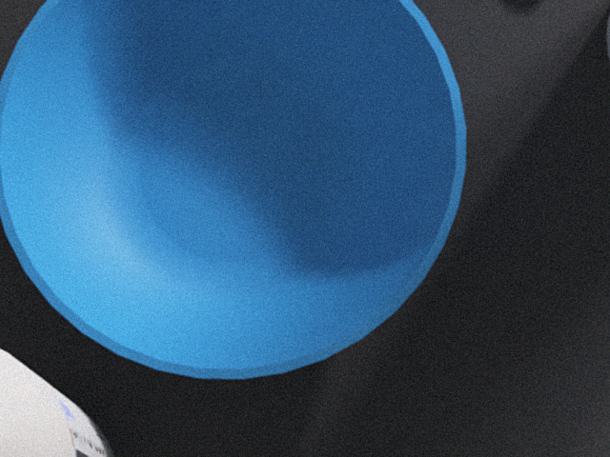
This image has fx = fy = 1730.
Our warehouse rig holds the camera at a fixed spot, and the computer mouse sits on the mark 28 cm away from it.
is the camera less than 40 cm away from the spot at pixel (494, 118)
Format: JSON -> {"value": false}
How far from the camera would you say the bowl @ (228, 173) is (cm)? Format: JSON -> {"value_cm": 57}
